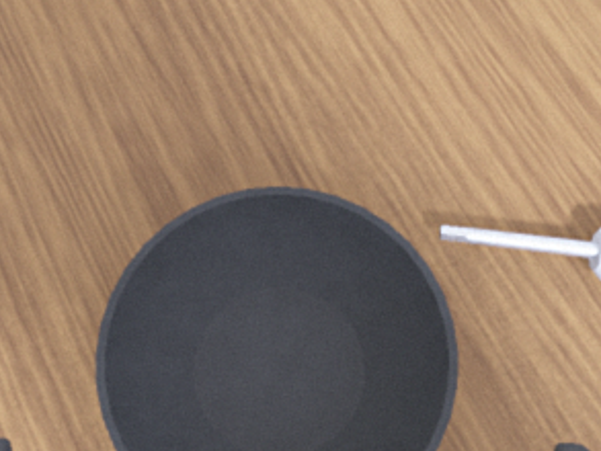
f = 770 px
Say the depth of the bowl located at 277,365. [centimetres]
27.8 centimetres, roughly.
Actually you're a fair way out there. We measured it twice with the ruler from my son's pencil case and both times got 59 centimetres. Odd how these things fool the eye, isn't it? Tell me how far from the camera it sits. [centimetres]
No need to estimate: it's 59 centimetres.
